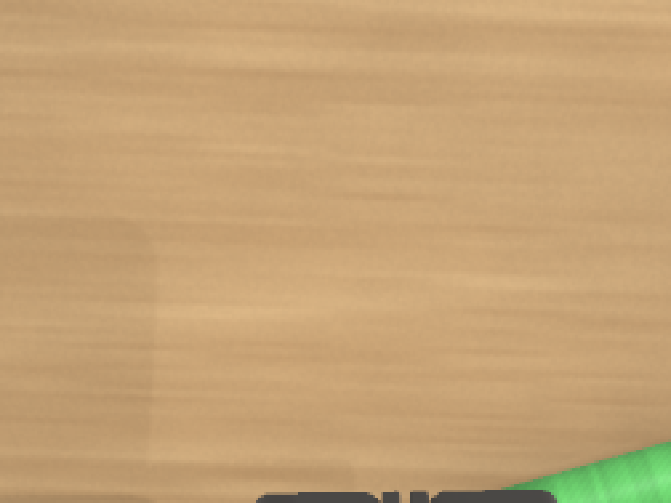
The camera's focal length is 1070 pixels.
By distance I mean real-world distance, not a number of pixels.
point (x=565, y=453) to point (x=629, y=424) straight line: 1 cm.
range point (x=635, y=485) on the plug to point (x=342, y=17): 7.2 cm.
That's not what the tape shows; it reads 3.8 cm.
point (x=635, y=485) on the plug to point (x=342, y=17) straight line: 3.8 cm.
